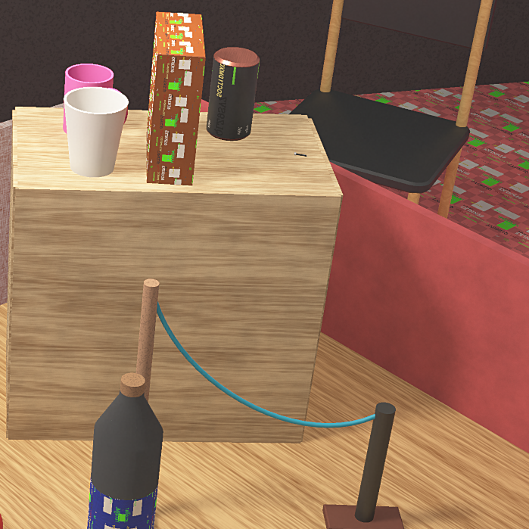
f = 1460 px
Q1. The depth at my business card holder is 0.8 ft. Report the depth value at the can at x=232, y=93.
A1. Along the camera's viewing axis, the can at x=232, y=93 is 6.8 ft out.

